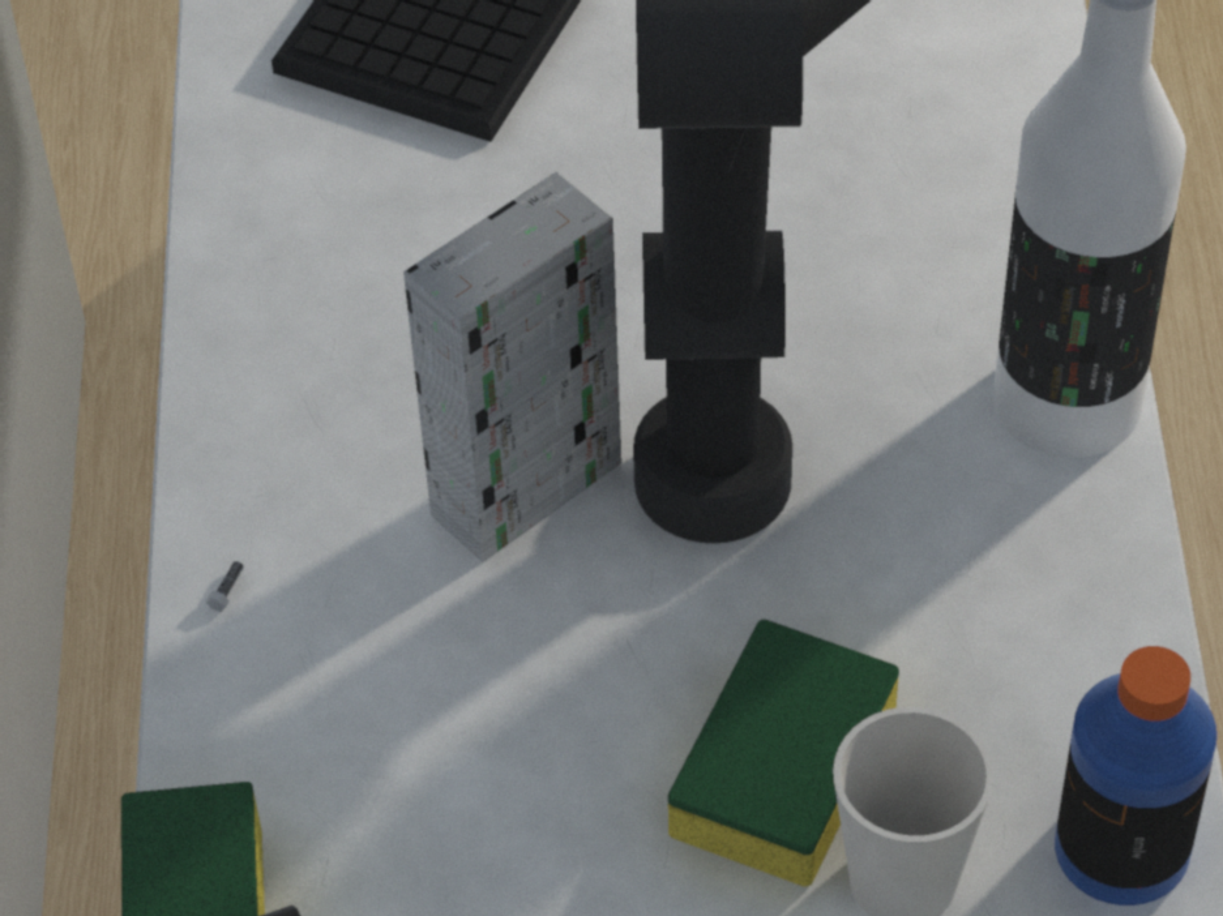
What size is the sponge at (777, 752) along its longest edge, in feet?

0.4 feet

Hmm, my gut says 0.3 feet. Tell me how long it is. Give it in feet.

0.4 feet

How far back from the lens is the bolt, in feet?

5.1 feet

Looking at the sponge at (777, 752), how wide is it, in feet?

0.2 feet

